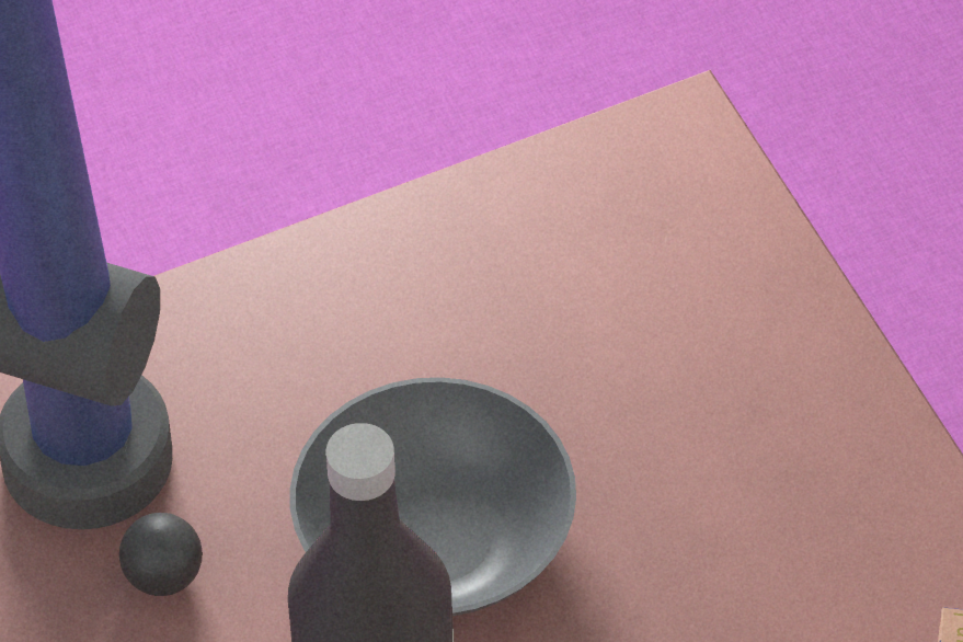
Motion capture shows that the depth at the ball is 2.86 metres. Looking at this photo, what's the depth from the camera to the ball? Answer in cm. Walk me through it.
Distance ≈ 286.0 cm (as stated)
So the depth is 286.0 cm.
